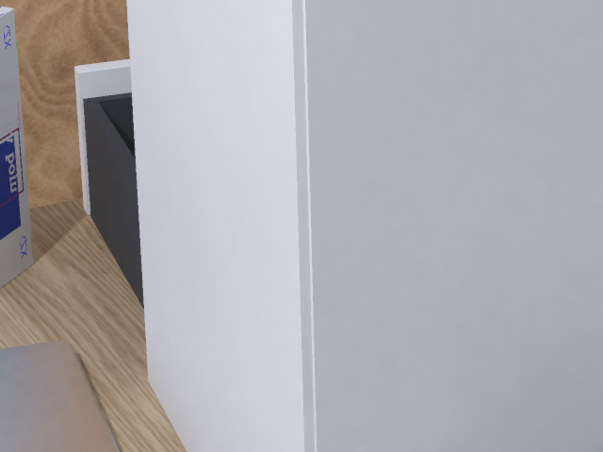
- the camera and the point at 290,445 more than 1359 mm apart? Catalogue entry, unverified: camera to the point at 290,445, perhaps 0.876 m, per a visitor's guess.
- No
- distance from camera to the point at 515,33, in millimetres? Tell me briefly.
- Roughly 1054 mm from the viewpoint.
